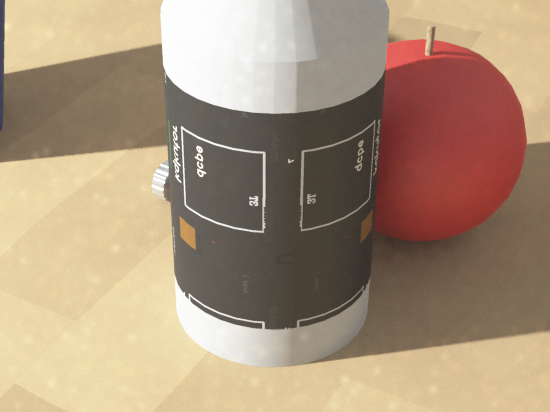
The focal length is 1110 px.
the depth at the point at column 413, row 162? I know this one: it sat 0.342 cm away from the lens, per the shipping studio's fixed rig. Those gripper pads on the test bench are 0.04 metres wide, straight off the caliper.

About 0.342 metres, going by the photo. Is 0.342 cm a typo?

